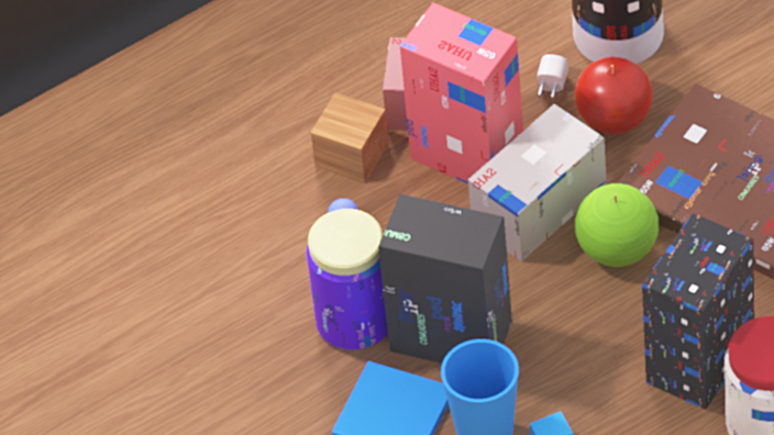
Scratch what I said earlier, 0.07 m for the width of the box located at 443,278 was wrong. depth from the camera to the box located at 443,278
4.39 m
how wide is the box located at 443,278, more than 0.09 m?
Yes
